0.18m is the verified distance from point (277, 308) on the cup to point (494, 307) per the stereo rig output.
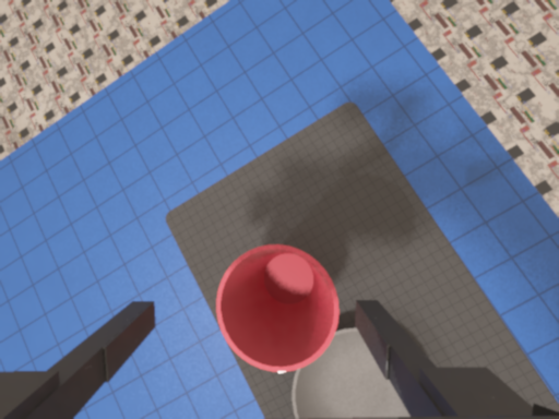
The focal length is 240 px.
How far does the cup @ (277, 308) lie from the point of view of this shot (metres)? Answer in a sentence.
The depth is 0.207m.
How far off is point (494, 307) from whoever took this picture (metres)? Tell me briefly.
0.2m.
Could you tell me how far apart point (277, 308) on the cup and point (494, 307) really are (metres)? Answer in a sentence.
It's 0.18m.
